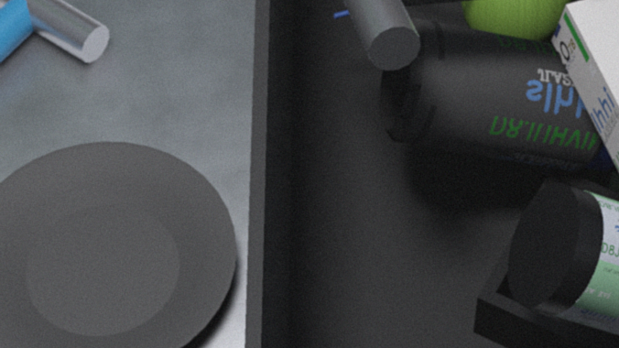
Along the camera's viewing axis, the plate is 94 centimetres out.
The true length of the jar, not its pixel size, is 12.1 centimetres.
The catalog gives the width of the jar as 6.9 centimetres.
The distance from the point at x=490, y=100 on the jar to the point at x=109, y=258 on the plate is 25.5 centimetres.
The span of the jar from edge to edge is 6.9 centimetres.
